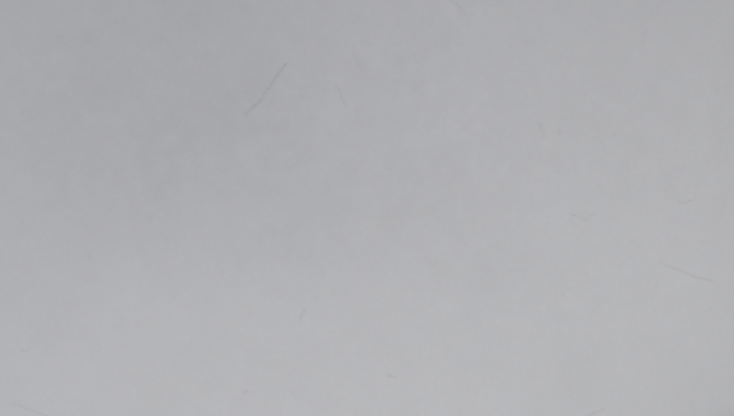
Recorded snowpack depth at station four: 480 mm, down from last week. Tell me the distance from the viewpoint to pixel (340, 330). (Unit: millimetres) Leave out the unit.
180
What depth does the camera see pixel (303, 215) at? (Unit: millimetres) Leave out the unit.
175
